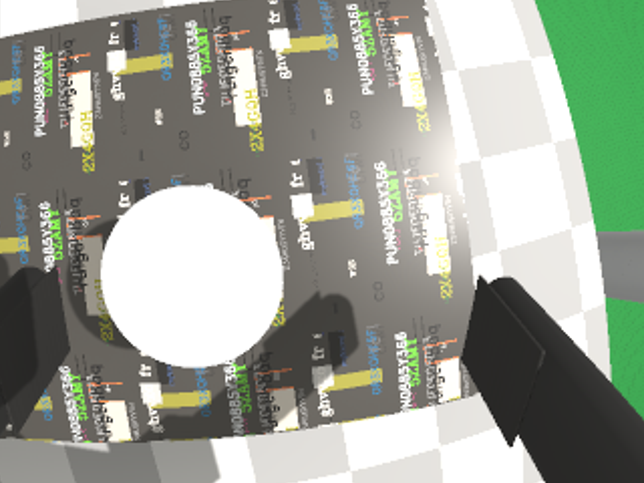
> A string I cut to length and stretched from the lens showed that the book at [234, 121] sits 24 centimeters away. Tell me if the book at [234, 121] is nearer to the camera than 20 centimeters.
No
